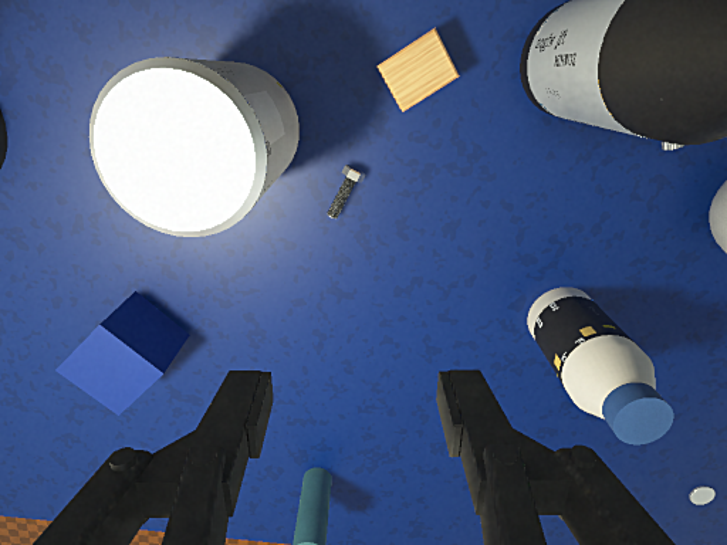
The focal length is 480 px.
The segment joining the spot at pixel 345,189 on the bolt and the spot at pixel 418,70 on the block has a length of 8cm.
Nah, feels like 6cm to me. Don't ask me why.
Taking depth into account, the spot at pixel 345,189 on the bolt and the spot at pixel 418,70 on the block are 8cm apart.
